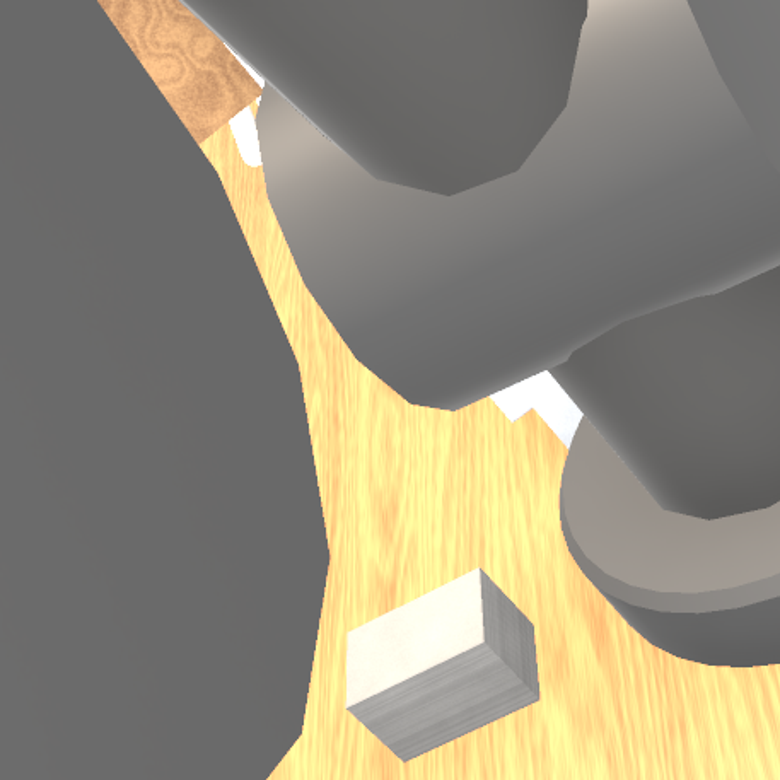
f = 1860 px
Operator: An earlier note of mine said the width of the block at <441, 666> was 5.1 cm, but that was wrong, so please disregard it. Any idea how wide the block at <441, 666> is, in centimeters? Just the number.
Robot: 4.5
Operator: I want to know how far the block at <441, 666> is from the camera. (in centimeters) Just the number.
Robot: 56.8
